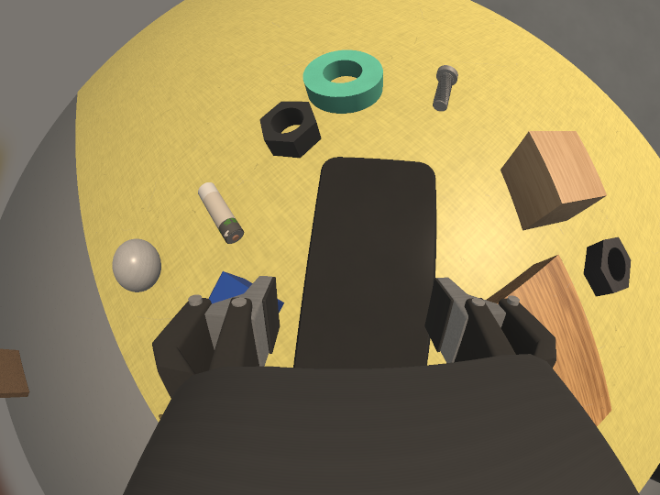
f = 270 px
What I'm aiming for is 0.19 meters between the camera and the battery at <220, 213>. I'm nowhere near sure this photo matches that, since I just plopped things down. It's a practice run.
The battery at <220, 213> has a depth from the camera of 0.17 meters.
